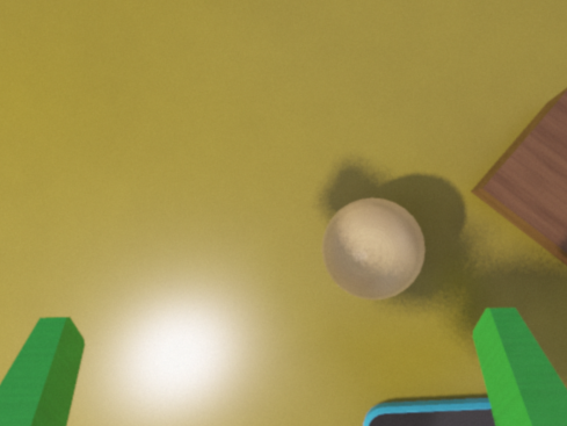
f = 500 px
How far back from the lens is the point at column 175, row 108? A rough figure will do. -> 24 cm
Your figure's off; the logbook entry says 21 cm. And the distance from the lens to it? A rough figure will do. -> 21 cm
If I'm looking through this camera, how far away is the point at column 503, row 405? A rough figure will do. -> 11 cm
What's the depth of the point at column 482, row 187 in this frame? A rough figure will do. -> 16 cm
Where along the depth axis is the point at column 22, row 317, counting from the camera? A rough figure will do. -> 23 cm
